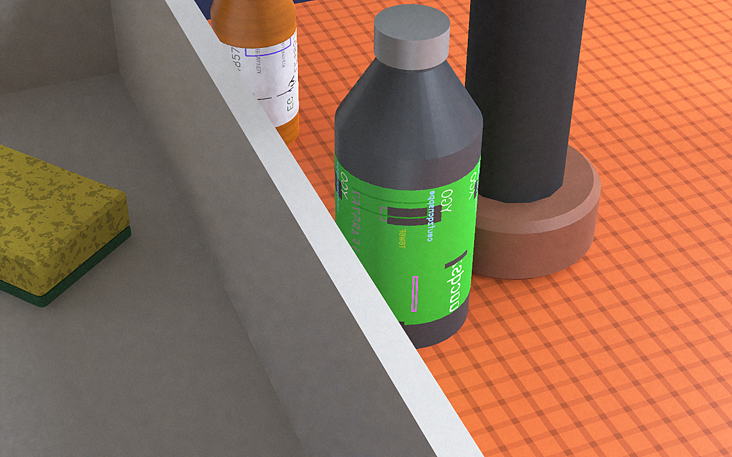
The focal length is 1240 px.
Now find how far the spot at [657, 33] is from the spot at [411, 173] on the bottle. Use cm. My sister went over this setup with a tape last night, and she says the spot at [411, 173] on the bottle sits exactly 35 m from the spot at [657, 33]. Roughly 35 cm. The 35 m figure must have the wrong number or unit.
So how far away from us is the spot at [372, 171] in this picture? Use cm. approximately 49.8 cm
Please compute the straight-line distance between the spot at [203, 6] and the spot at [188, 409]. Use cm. approximately 195.5 cm
